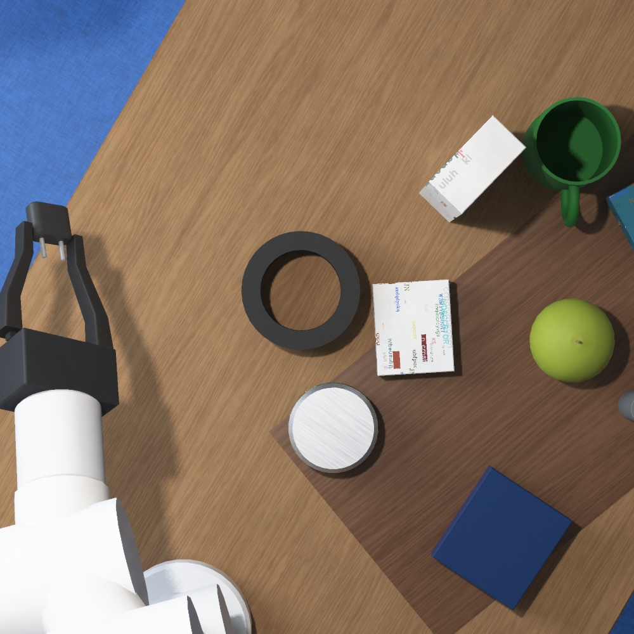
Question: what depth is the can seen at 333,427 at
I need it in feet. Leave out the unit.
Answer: 6.7

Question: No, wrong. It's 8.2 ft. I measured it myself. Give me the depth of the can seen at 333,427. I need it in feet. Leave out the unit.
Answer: 8.2

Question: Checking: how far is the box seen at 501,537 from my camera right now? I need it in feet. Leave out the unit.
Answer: 8.2

